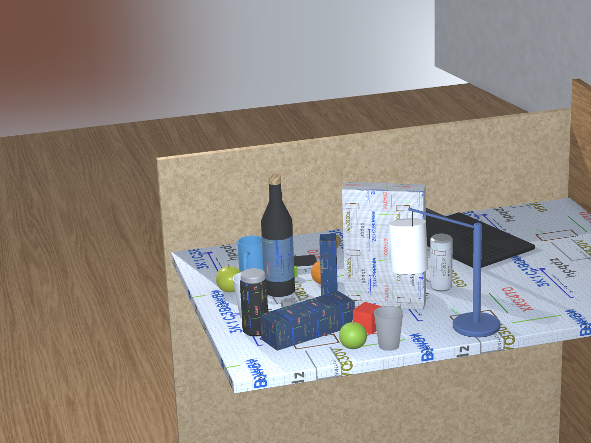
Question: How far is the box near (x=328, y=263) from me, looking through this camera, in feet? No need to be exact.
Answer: Its depth is about 11 feet.

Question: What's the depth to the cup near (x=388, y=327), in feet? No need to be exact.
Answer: Looks like 11 feet.

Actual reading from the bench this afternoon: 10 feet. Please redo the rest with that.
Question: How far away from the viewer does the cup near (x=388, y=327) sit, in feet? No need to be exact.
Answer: Depth: 10 feet.

